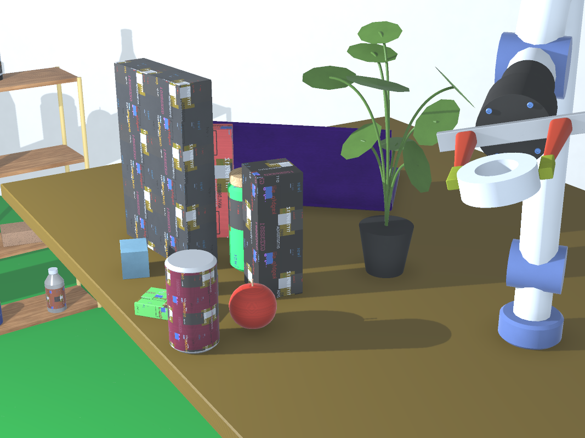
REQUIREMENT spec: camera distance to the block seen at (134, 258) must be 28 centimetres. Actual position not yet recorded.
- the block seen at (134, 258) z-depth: 136 centimetres
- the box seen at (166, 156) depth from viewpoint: 136 centimetres
